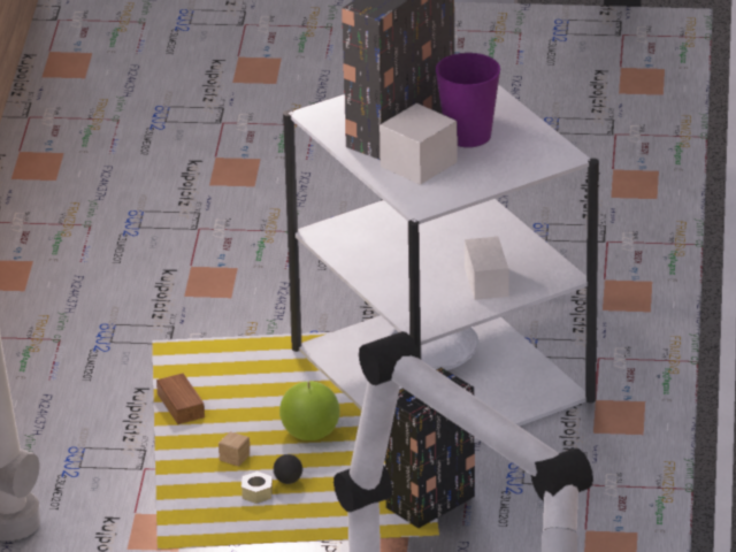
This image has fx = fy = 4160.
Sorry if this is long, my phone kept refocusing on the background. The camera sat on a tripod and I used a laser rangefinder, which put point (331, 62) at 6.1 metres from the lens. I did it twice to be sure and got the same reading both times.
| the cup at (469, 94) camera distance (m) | 5.15 |
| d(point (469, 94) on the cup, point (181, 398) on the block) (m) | 0.57 |
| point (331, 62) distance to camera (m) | 6.1 |
